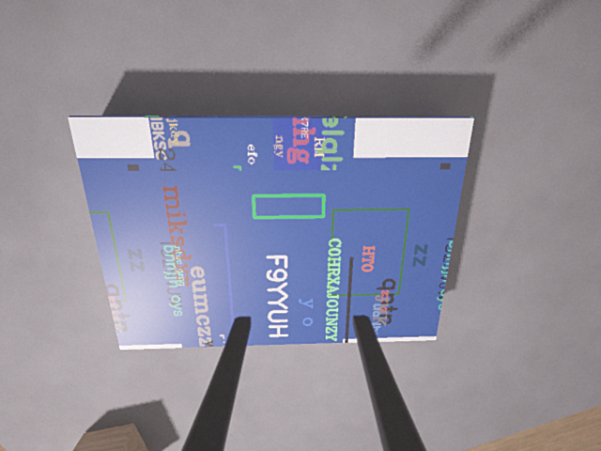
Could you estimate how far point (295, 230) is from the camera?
7.5 inches
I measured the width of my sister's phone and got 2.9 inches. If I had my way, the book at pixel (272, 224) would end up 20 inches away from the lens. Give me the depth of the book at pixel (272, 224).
7.4 inches
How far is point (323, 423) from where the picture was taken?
11.2 inches
